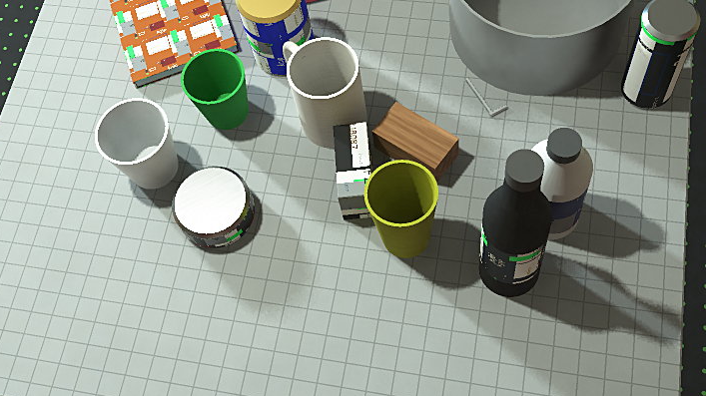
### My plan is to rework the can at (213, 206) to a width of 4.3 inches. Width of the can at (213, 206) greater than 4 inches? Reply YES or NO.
NO

